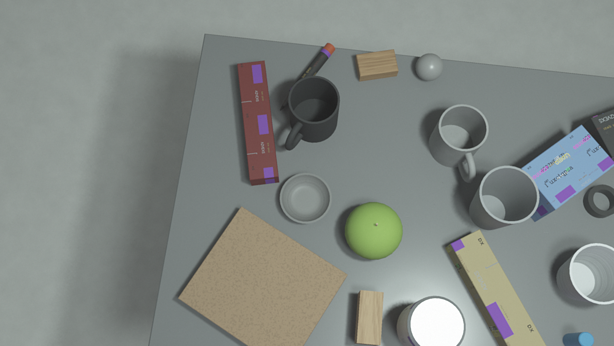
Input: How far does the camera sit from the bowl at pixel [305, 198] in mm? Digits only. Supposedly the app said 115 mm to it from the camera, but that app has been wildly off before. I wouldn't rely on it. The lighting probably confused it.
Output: 965
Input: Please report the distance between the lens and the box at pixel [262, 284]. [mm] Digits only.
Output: 910
